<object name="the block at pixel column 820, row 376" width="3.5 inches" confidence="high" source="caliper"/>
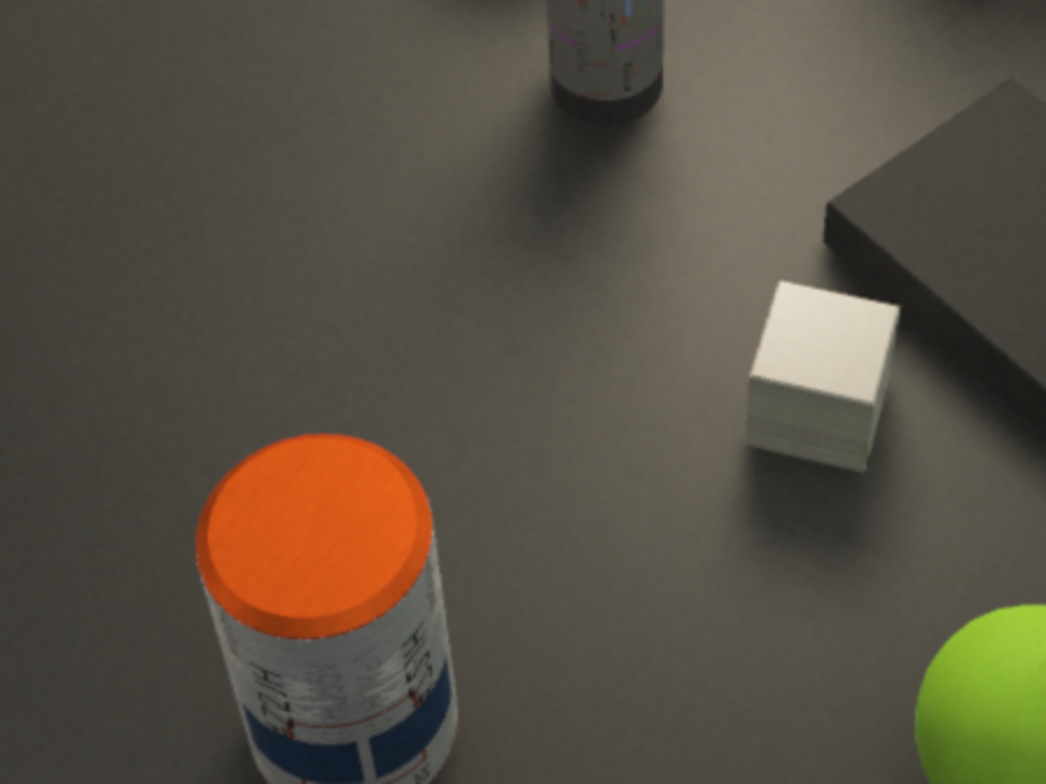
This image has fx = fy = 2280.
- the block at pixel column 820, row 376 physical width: 3.5 inches
